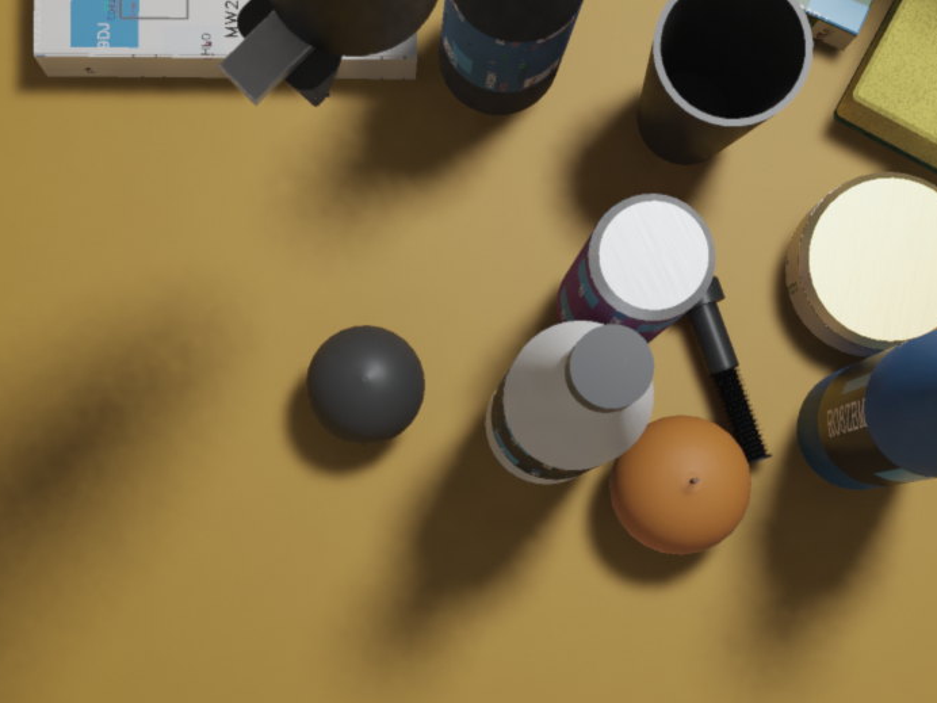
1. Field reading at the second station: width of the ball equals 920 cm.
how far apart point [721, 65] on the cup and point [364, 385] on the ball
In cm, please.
Approx. 23.5 cm
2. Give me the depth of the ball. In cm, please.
Approx. 77.3 cm
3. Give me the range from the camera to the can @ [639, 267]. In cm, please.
Approx. 69.7 cm
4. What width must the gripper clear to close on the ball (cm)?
It looks closer to 5.5 cm, so I'd double-check that 920 cm.
